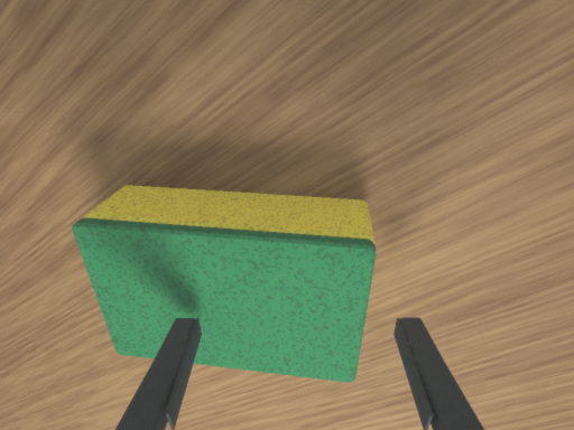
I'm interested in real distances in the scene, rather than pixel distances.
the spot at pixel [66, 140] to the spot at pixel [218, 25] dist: 8.9 cm
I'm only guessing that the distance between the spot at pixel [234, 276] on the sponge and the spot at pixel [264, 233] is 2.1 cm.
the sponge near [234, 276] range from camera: 13 cm
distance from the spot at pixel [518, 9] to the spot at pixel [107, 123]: 16 cm
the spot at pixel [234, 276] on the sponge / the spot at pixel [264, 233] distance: 2.2 cm
